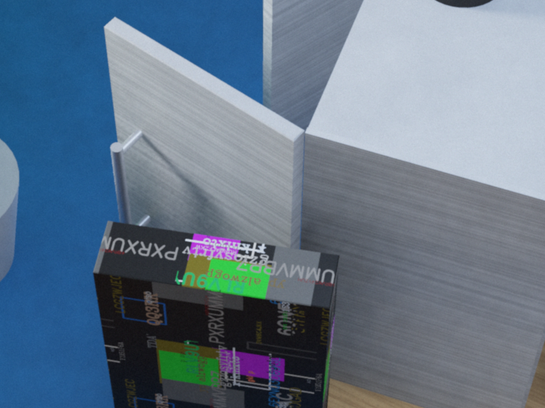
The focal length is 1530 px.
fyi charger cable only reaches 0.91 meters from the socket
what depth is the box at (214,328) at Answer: 1.26 meters
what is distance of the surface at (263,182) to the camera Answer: 1.27 meters
